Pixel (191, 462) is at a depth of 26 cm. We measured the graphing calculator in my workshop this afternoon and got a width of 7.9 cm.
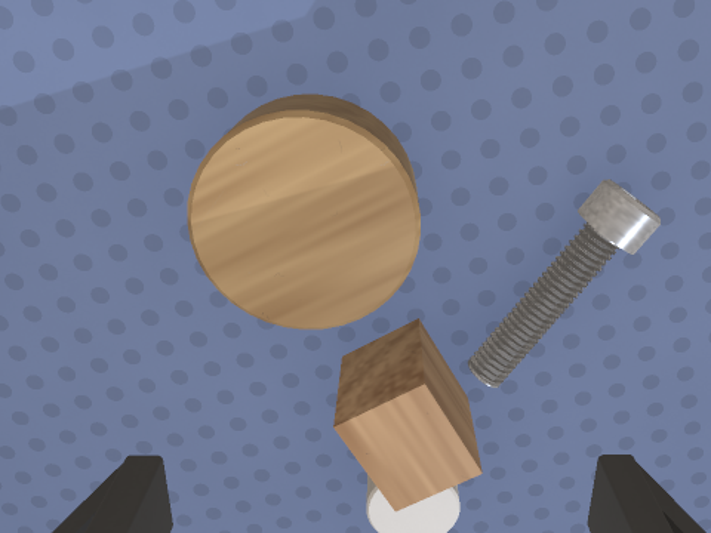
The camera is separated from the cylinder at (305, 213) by 18.5 cm.
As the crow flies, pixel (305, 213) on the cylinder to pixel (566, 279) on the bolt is 8.5 cm.
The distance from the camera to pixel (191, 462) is 26 cm.
